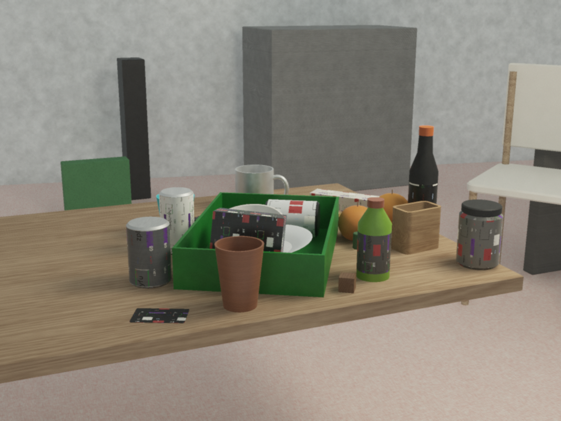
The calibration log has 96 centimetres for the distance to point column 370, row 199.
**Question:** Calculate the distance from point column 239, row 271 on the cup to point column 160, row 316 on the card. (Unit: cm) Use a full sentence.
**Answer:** Going straight from point column 239, row 271 on the cup to point column 160, row 316 on the card covers 10.7 centimetres.

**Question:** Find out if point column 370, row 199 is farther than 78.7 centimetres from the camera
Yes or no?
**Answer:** Yes

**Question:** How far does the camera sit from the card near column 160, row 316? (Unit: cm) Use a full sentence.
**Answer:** The range from the camera to the card near column 160, row 316 is 86.6 centimetres.

